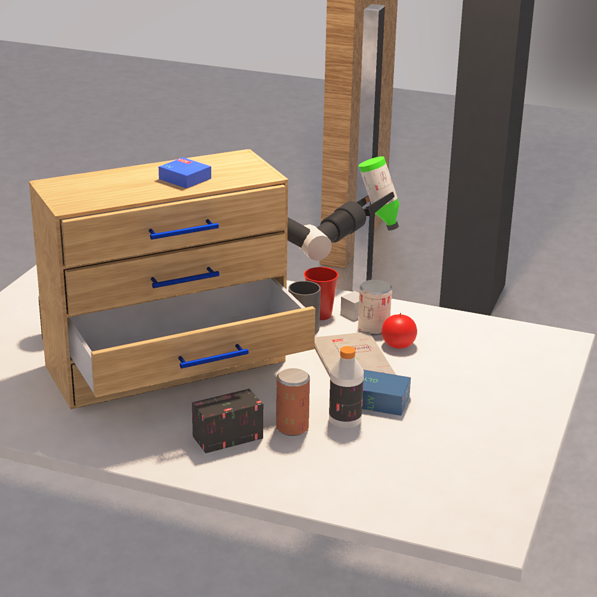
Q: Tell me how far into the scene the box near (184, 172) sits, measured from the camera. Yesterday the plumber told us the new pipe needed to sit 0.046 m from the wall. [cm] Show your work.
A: Actual span ≈ 9.8 cm
Endpoints: (161, 165), (207, 180)
Span in pixels = √((207 - 161)² + (180 - 165)²) = 48 px
Focal length ≈ 1220 px
Depth = focal length · actual span / span in pixels = 1220 · 9.8 / 48 = 249.1 cm
